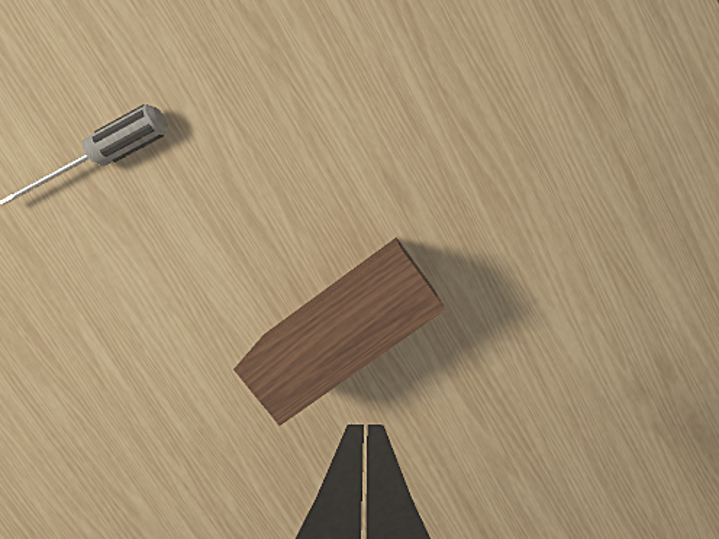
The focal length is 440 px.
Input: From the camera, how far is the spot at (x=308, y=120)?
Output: The camera is 266 mm from the spot at (x=308, y=120).
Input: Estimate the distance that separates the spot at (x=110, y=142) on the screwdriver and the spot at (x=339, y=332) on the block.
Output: Looks like 171 mm.
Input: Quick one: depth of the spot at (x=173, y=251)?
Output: Around 283 mm.
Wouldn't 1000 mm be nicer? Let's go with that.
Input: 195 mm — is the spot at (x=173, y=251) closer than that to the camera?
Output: Nope.
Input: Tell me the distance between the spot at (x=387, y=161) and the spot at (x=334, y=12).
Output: 90 mm or so.
